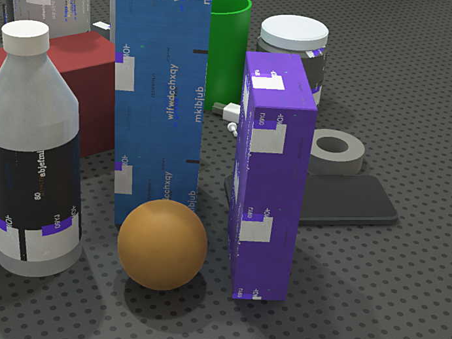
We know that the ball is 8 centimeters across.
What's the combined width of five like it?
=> Going by the figure you gave, it's 40 centimeters.
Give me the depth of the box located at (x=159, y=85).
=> The camera is 66.2 centimeters from the box located at (x=159, y=85).
